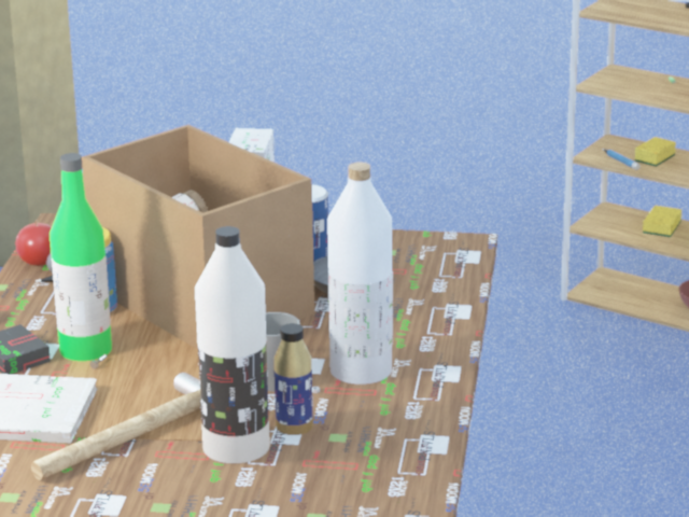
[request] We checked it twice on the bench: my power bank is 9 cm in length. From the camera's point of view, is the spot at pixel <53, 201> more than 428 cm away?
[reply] Yes.
